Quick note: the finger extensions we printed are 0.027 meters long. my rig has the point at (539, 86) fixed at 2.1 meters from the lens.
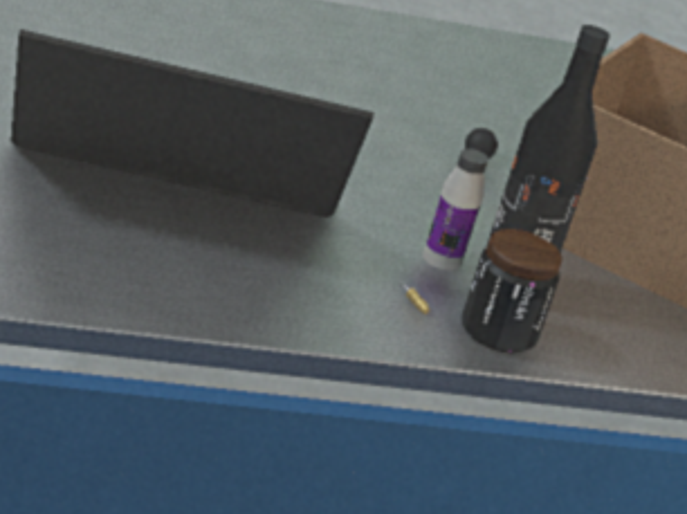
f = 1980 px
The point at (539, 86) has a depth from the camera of 2.1 meters.
